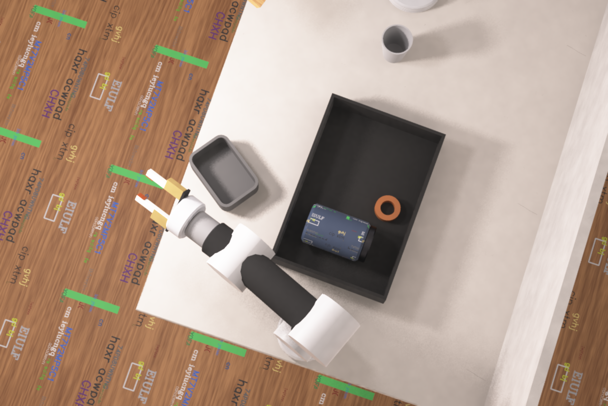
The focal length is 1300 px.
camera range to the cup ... 9.5 feet
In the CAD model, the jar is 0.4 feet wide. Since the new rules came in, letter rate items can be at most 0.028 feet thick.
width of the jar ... 0.4 feet
